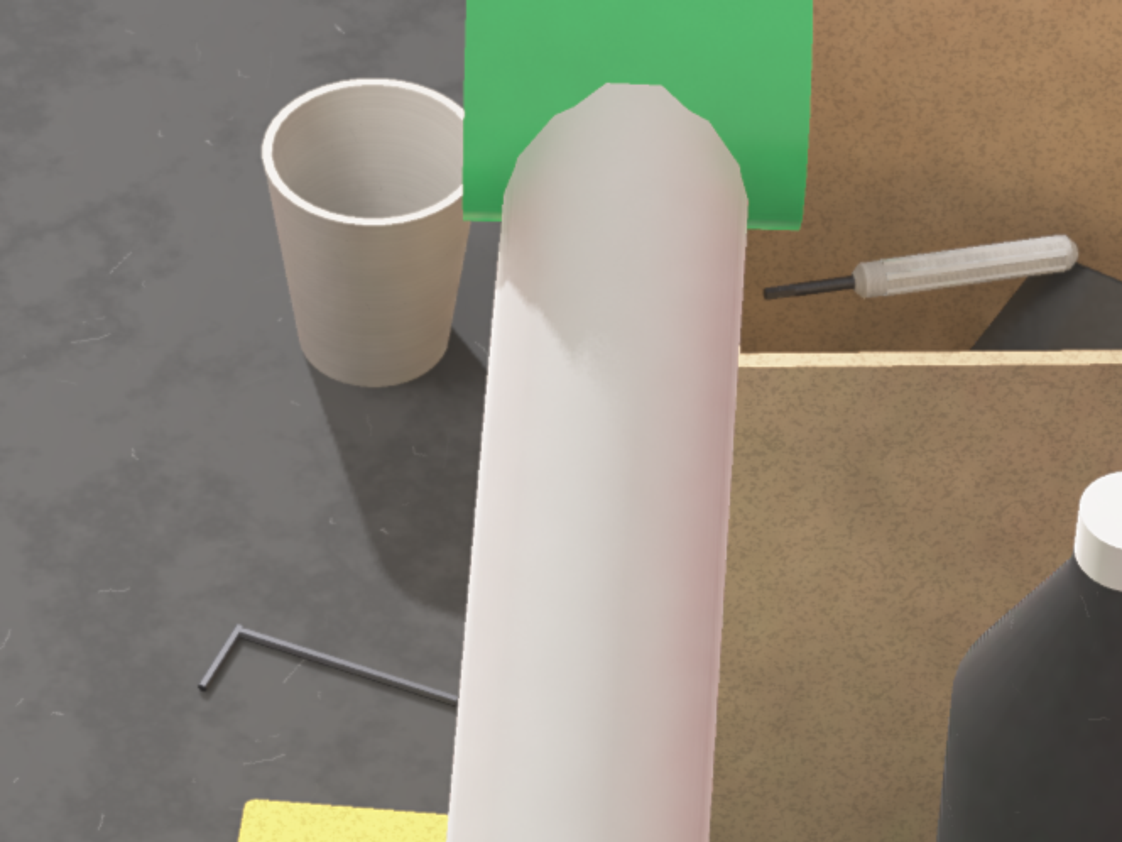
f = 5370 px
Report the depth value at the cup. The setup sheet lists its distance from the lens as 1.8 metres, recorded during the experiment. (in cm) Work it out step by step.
Depth = 180.0 cm (as stated)
There's nothing to calculate: the depth is 180.0 cm.
